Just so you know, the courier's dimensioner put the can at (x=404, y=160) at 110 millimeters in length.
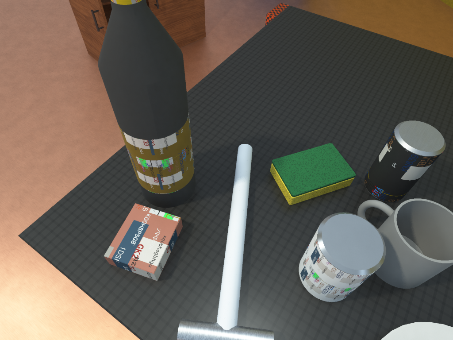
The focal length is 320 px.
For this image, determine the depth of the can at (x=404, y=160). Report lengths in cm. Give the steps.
True size ≈ 11.0 cm (your figure)
Edges: (371, 194), (431, 125)
Apparent size = √((431 − 371)² + (194 − 125)²) = 91 px
Distance from the camera = focal length × true size ÷ apparent size = 320 × 11.0 ÷ 91 = 38.7 cm
